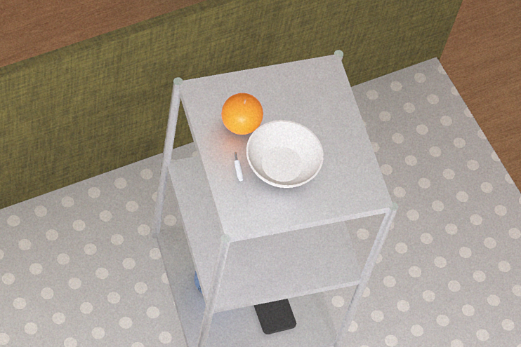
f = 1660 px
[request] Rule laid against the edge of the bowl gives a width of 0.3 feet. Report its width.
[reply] 0.3 feet
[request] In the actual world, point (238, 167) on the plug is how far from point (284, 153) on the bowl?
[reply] about 0.2 feet
